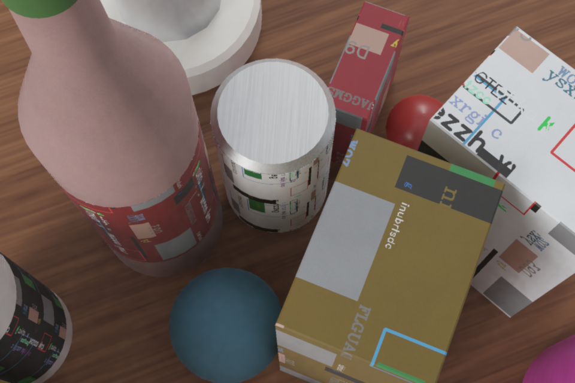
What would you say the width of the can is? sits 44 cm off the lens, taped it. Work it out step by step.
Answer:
Distance ≈ 44.0 cm (as stated)
Edge pixels: (215, 145), (332, 145)
Apparent size = 332 - 215 = 117 px
Focal length ≈ 840 px
Real size = distance × apparent size / focal length = 44.0 × 117 / 840 = 6.1 cm
